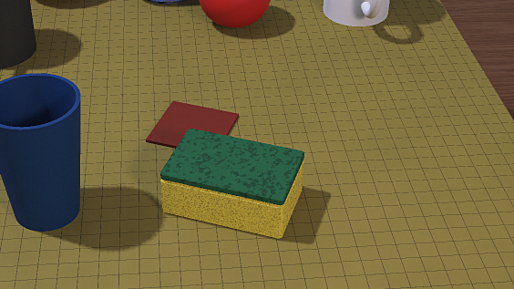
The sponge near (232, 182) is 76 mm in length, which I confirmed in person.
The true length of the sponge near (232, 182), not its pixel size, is 76 mm.
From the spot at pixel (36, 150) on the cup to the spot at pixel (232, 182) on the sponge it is 104 mm.
